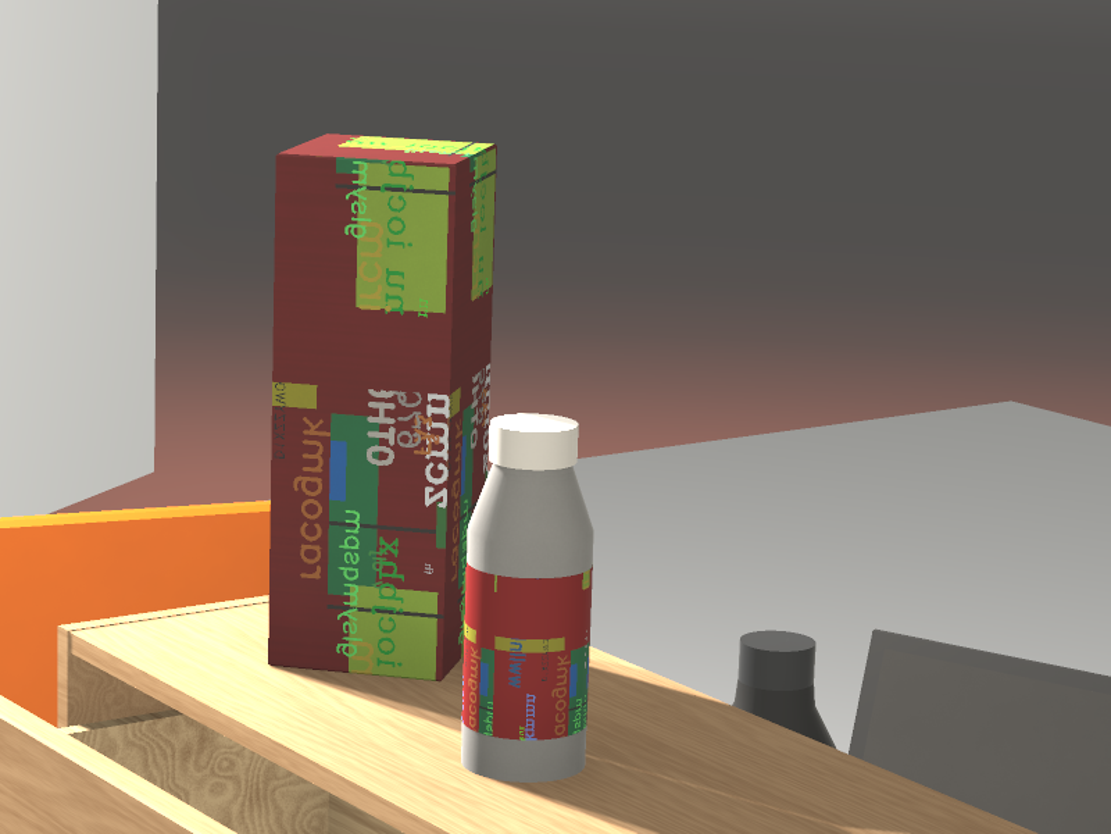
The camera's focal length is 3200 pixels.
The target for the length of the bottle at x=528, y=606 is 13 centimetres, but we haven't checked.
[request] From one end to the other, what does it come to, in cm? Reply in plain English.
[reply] The overall length of the bottle at x=528, y=606 works out to 12.5 centimetres.
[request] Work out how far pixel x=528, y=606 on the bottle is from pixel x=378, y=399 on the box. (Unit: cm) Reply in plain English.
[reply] The Euclidean distance from pixel x=528, y=606 on the bottle to pixel x=378, y=399 on the box measures 14 centimetres.
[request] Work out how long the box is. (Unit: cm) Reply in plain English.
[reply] The overall length of the box works out to 20.2 centimetres.
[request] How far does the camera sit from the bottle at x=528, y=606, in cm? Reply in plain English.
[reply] The distance between the lens and the bottle at x=528, y=606 is 107.4 centimetres.
